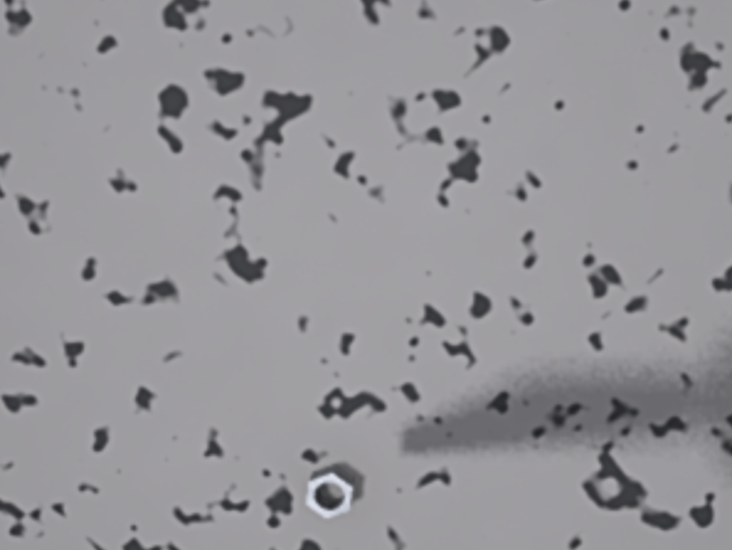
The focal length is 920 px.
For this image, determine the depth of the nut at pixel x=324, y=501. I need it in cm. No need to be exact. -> ~21 centimetres
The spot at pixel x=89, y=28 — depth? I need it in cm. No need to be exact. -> ~19 centimetres
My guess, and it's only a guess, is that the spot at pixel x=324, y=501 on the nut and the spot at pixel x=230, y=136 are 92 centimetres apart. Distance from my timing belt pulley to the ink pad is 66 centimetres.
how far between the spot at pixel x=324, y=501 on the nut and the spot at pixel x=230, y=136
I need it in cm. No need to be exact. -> ~8 centimetres
